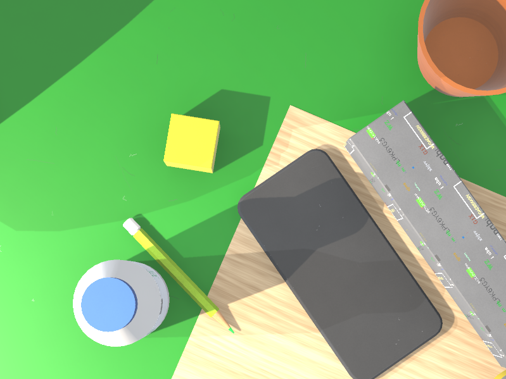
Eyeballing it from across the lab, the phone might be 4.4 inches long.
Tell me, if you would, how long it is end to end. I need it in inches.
5.8 inches
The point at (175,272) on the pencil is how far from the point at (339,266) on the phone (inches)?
4.3 inches
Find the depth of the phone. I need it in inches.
27.5 inches
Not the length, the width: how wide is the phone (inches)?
2.8 inches
